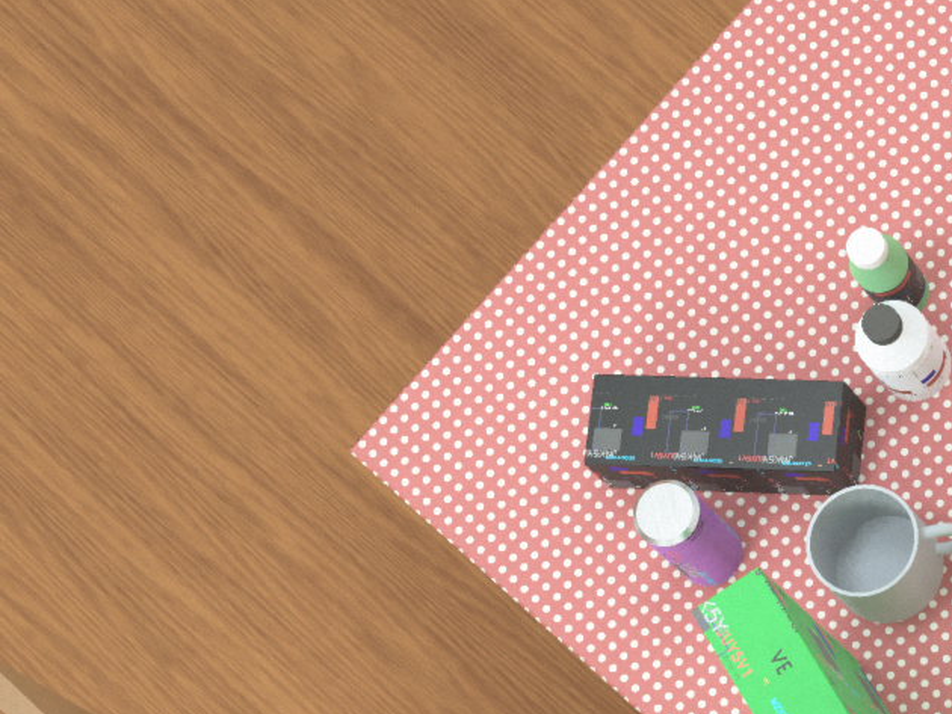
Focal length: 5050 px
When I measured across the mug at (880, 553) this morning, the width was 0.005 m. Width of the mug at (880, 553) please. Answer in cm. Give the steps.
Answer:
0.005 m can't be right, so I'll go by the picture.
Distance from the camera ≈ 390.4 cm
Opposite edges: (811, 524), (939, 582)
Size in the image = √((939 − 811)² + (582 − 524)²) = 141 px
Physical size = distance from the camera × size in the image ÷ focal length = 390.4 × 141 ÷ 5050 = 10.9 cm
